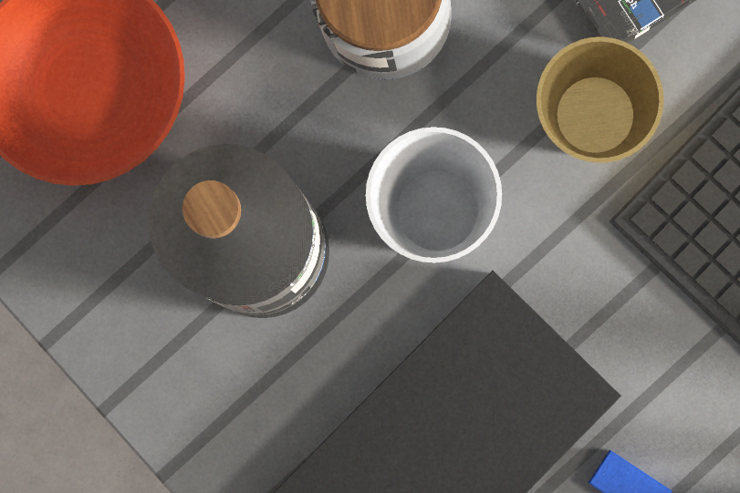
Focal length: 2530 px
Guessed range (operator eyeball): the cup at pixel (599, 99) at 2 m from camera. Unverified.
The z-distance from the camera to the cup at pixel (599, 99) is 1.66 m.
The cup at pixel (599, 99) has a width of 0.08 m.
